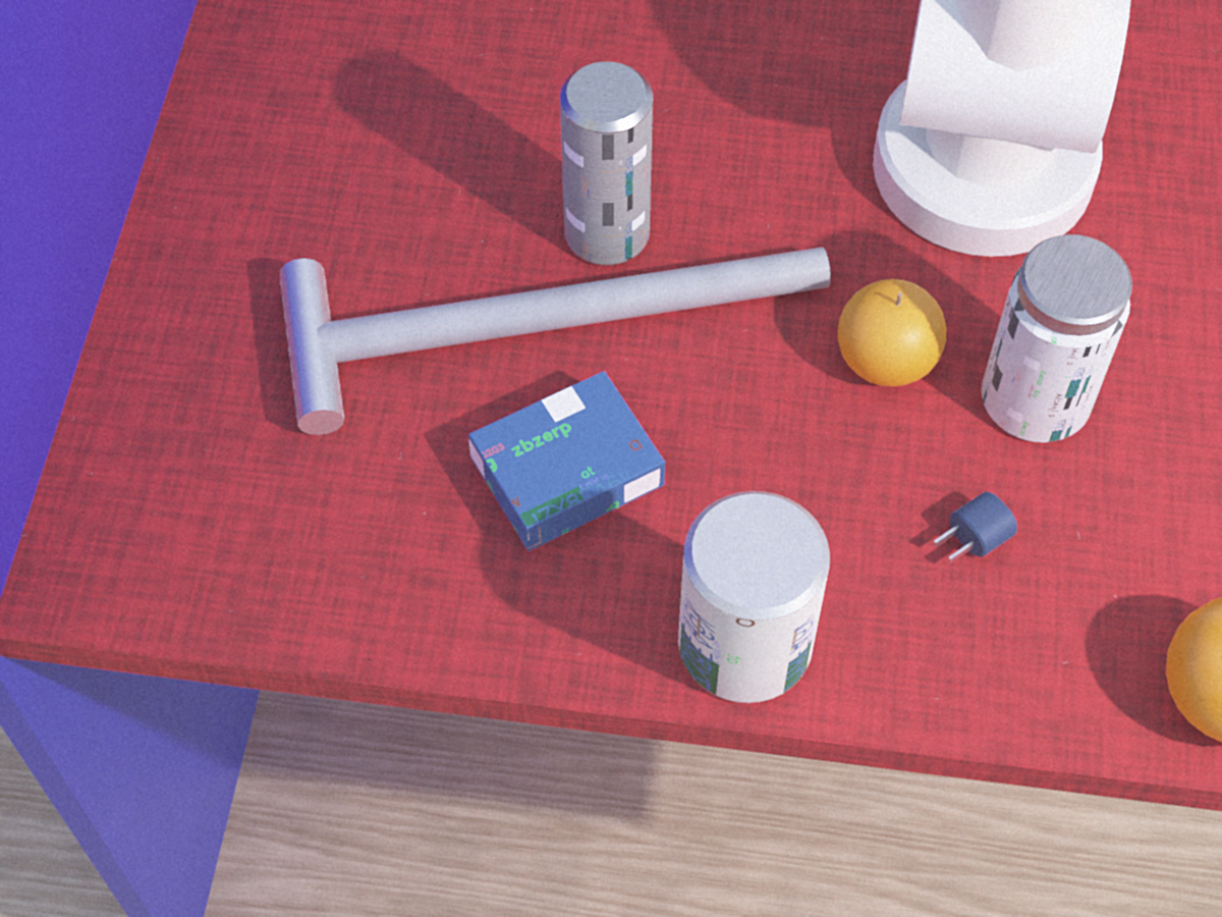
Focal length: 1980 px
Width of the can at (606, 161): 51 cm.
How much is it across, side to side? I think there's been a mix-up: it looks like 51 mm, not 51 cm.
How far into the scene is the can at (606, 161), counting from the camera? About 1142 mm
